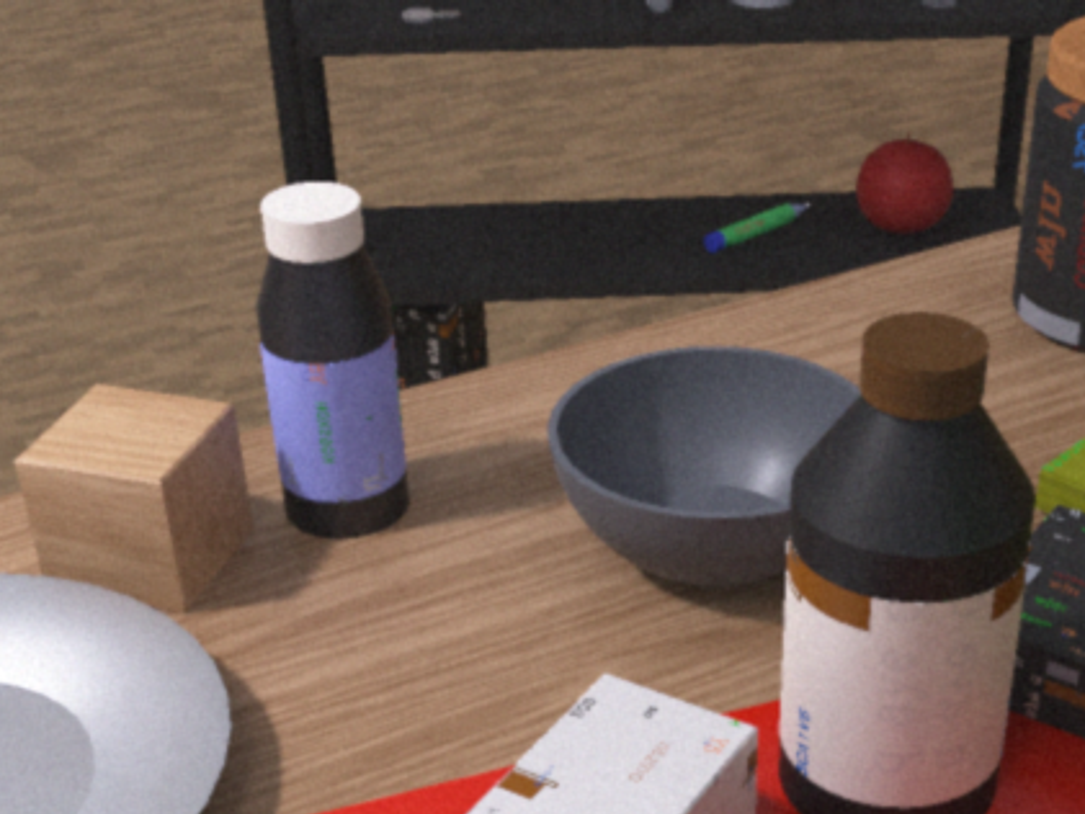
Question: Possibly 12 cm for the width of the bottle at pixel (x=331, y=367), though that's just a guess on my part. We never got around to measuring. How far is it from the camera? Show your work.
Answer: Physical size ~ 4.1 cm
Edge pixels: (266, 369), (394, 352)
Apparent size = sqrt((394 - 266)**2 + (369 - 352)**2) = 129 px
Focal length ~ 1880 px
Depth = focal length * physical size / apparent size = 1880 * 4.1 / 129 = 59.8 cm
